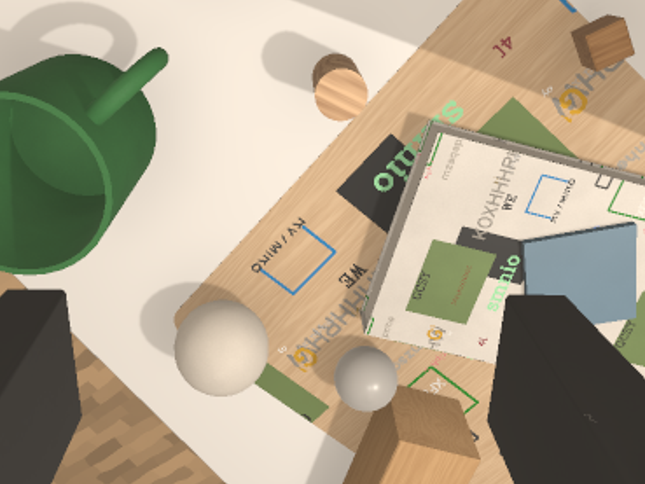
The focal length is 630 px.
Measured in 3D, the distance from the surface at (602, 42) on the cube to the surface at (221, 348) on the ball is 25.7 cm.
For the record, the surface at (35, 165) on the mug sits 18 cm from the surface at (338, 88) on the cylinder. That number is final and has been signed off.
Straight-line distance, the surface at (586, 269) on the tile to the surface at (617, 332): 5.2 cm.
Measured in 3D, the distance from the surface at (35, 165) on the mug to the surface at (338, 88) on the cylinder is 18 cm.
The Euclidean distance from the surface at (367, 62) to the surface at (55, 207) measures 18.7 cm.
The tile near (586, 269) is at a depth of 35.9 cm.
